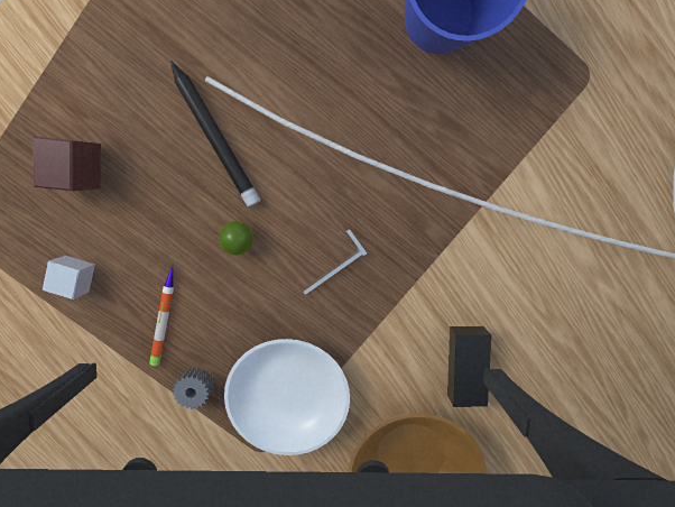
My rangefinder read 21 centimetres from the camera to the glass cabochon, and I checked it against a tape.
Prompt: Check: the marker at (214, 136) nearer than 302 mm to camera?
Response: no

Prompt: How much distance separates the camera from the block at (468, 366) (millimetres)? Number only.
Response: 383

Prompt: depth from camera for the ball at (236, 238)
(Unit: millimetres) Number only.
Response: 358

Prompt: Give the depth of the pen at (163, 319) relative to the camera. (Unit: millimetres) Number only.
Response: 390

